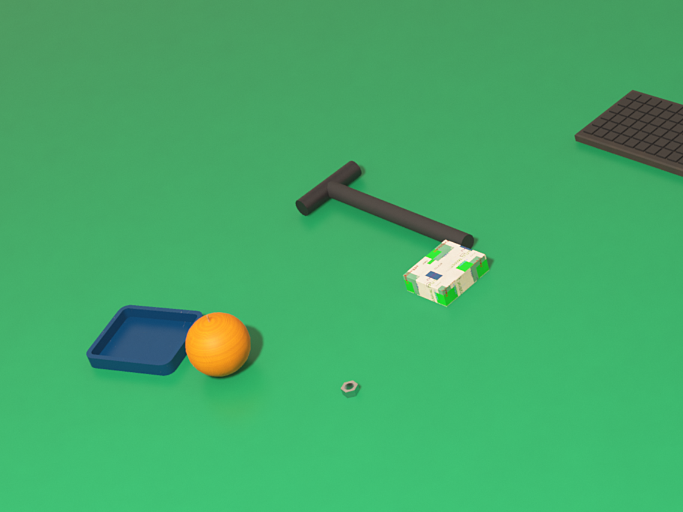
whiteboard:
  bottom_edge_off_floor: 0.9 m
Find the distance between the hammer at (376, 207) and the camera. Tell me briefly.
Around 2.37 m.
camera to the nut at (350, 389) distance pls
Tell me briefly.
The camera is 2.08 m from the nut at (350, 389).
